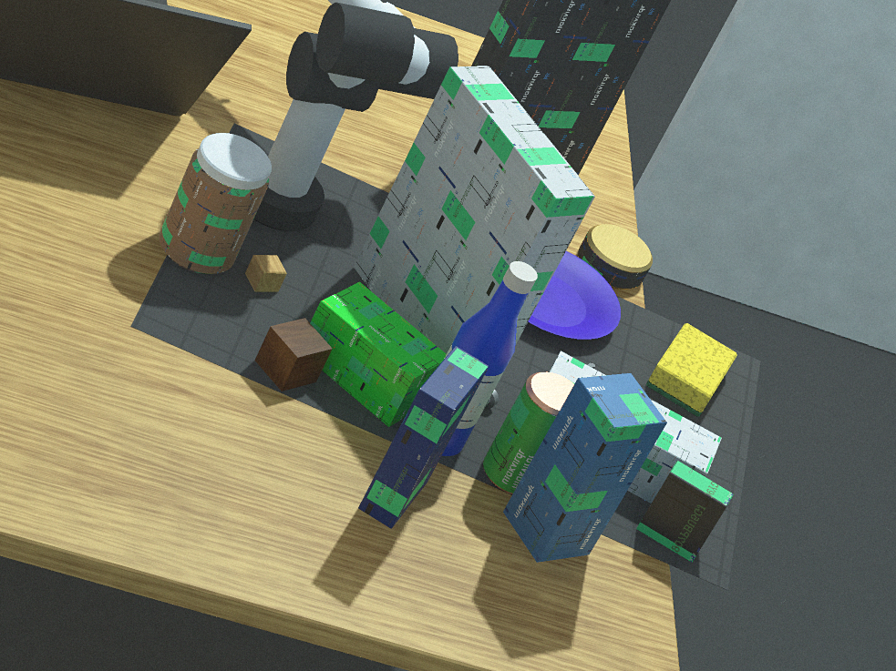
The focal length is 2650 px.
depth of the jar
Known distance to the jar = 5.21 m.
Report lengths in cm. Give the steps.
Depth = 521.0 cm, as given
There's nothing to calculate: the depth is 521.0 cm.
